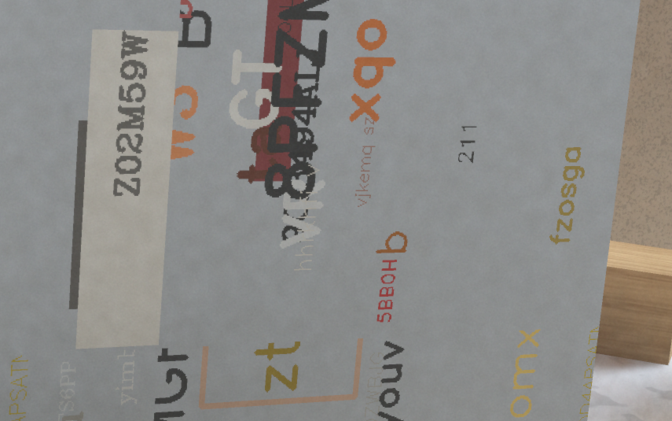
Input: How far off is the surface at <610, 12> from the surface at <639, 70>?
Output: approx 210 mm
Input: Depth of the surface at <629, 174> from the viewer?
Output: About 465 mm from the camera.
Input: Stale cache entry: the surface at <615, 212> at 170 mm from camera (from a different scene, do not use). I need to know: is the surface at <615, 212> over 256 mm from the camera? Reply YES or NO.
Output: YES
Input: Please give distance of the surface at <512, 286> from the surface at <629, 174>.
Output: Roughly 216 mm.
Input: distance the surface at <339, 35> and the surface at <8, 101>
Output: Looks like 45 mm.
